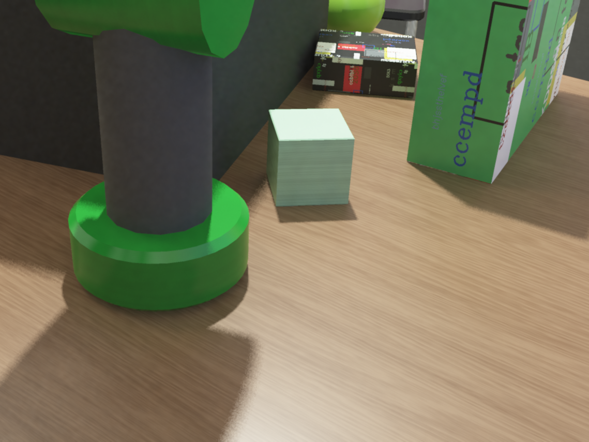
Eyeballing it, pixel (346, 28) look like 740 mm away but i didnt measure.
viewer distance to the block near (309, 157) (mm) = 464
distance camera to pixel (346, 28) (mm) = 731
